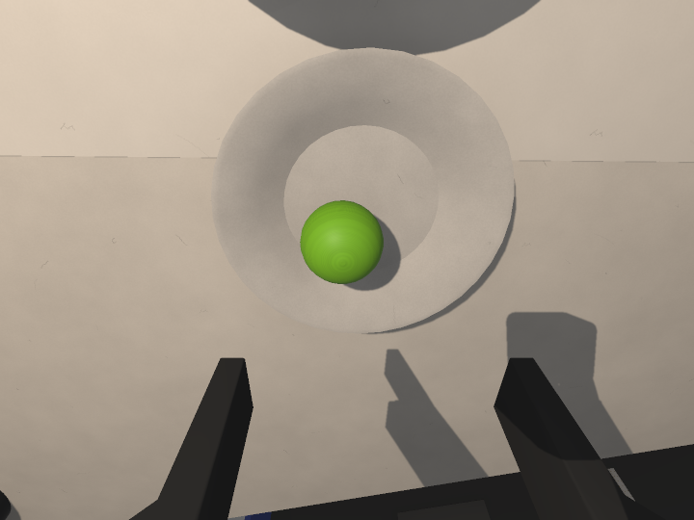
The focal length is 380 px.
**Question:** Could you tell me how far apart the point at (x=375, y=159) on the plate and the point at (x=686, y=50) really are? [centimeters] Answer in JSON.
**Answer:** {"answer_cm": 14.6}

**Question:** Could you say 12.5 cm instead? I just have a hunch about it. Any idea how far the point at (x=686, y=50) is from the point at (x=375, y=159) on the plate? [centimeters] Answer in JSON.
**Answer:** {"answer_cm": 14.6}

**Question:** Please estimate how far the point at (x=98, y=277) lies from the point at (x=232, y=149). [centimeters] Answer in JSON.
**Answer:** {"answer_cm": 12.1}

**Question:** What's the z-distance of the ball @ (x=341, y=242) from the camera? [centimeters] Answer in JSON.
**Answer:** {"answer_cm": 16.3}

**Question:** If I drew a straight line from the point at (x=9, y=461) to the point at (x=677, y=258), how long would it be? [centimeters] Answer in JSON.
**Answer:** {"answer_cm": 49.1}

